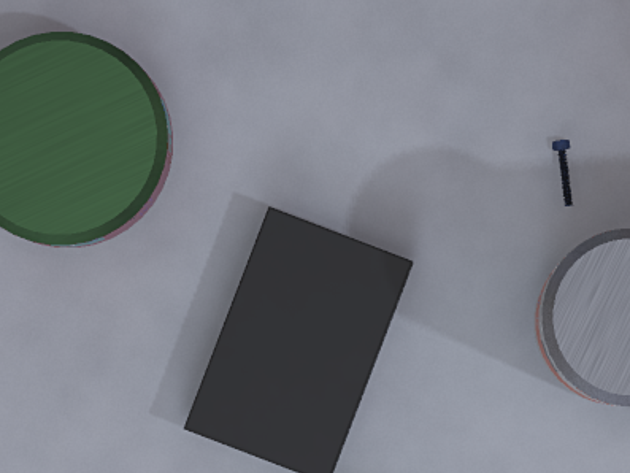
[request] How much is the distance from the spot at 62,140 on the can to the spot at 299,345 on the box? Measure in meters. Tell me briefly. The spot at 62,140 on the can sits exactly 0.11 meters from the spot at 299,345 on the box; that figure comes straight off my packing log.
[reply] It comes to 0.11 meters.
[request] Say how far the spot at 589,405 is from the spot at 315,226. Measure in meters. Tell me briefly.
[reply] It comes to 0.12 meters.
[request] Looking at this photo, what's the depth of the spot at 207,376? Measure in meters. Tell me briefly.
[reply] It's 1.2 meters away.
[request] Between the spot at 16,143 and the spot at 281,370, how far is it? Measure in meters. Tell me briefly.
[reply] Straight line: 0.12 meters.
